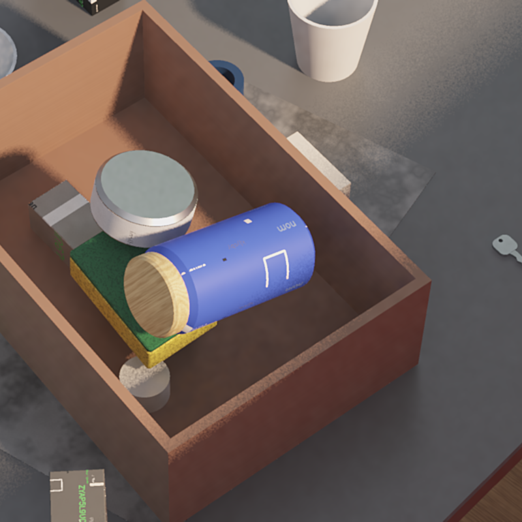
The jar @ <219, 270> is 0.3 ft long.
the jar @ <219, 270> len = 0.3 ft.
